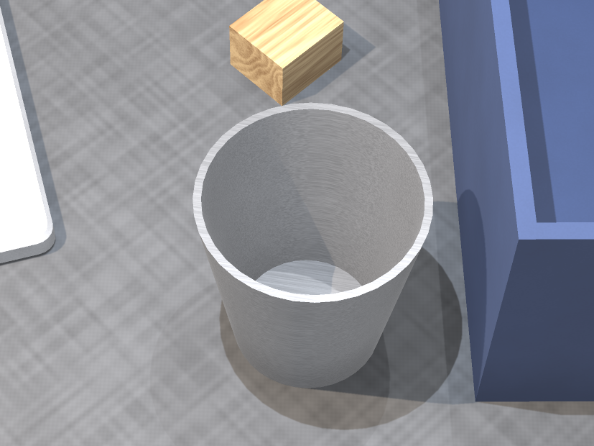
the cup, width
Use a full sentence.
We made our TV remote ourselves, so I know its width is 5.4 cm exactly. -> The cup measures 8.2 cm across.
